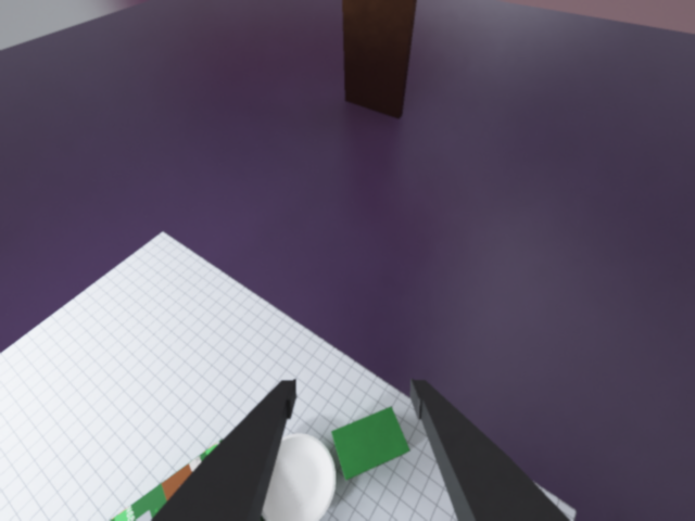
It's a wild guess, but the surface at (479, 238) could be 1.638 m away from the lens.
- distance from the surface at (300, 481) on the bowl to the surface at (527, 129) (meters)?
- 2.32 m
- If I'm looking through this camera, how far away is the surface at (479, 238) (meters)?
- 1.504 m
